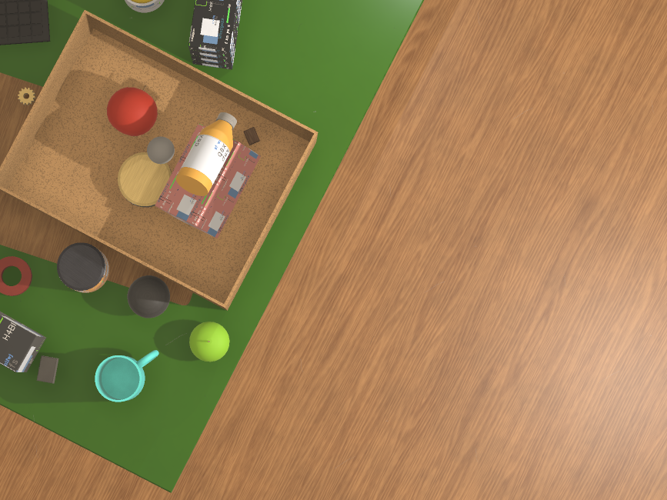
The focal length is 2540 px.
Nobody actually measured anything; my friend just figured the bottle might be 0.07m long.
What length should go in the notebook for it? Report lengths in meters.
0.14m
